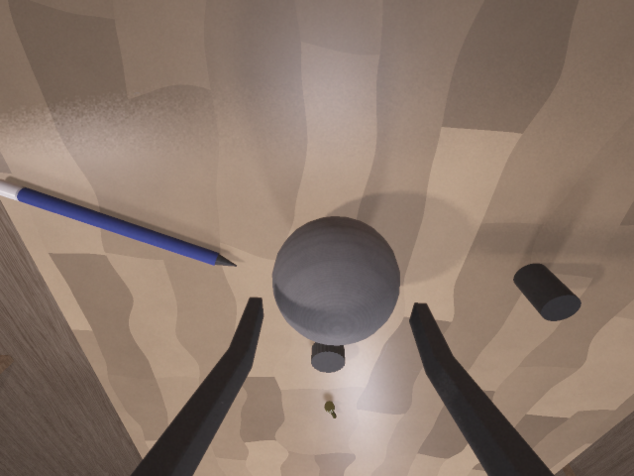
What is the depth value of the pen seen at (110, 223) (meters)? 0.17
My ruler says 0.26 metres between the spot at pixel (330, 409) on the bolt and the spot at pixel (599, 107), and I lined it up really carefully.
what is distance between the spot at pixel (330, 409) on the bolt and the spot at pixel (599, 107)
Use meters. 0.26
